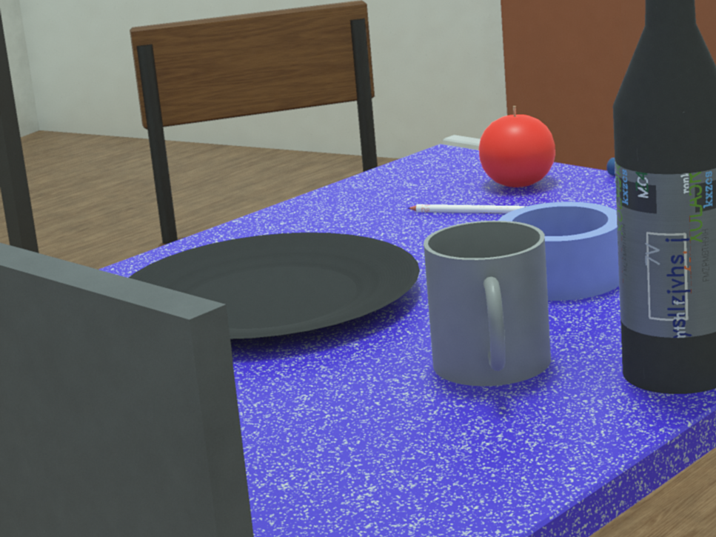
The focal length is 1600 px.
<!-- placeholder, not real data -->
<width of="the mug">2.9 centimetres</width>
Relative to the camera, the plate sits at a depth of 129.8 centimetres.
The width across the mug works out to 8.1 centimetres.
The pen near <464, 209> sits 144.6 centimetres from the camera.
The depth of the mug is 103.2 centimetres.
